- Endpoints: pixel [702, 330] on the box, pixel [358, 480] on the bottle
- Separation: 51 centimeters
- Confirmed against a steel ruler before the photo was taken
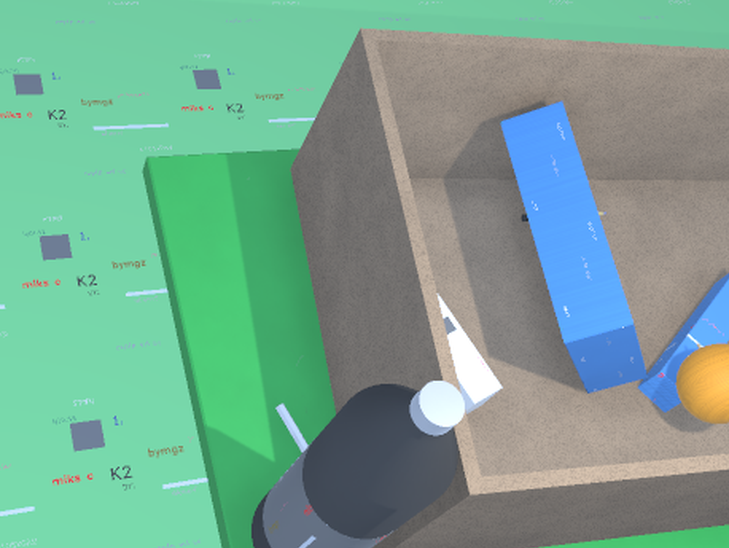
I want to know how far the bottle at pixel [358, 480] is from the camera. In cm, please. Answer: 67 cm
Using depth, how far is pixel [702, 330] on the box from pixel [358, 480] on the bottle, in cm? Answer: 51 cm
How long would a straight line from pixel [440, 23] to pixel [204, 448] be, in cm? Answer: 156.7 cm
